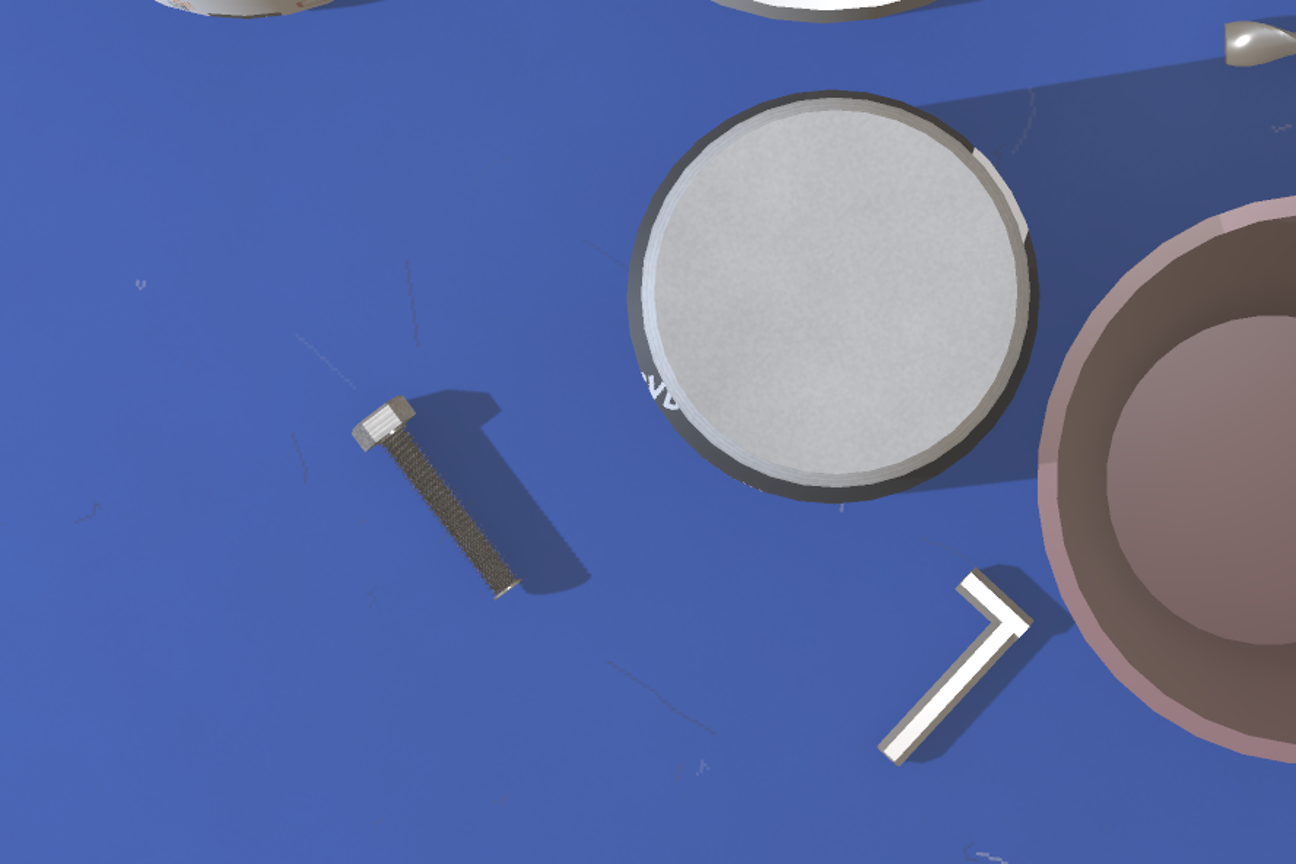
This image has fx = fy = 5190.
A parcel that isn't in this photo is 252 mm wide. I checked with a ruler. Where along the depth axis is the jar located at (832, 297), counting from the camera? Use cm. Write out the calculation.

Real size: about 6.4 cm
Opposite edges: (687, 442), (978, 151)
Size in pixels = sqrt((978 - 687)^2 + (442 - 151)^2) = 412 px
Depth = focal length * real size / size in pixels = 5190 * 6.4 / 412 = 80.6 cm
